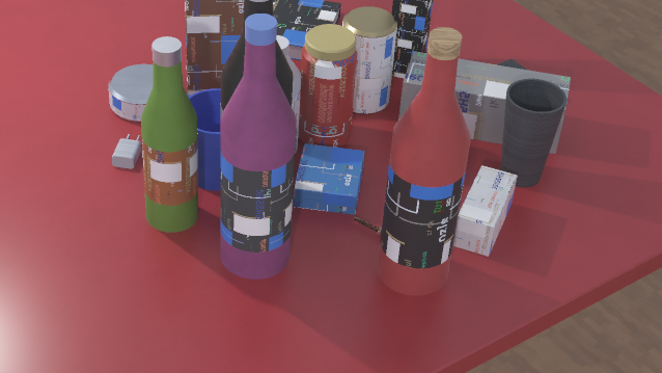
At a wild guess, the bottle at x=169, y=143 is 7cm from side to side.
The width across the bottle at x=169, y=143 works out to 6cm.
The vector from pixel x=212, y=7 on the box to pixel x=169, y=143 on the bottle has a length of 26cm.
